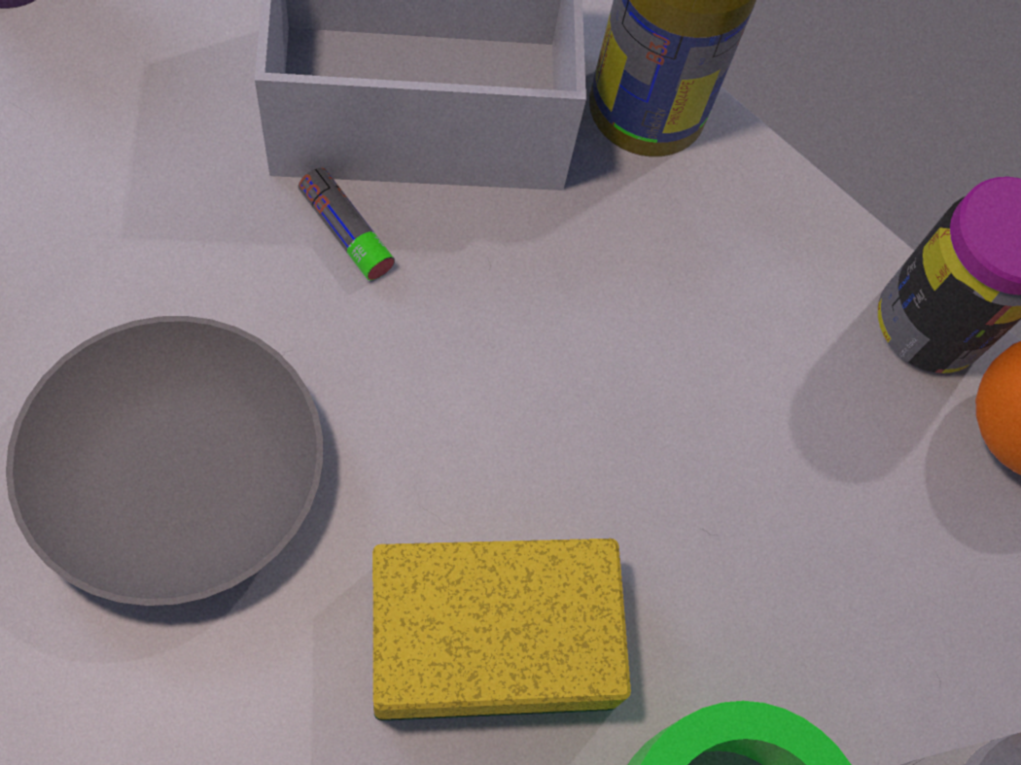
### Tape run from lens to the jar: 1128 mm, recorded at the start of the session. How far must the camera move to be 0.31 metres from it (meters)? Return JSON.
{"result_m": 0.818}

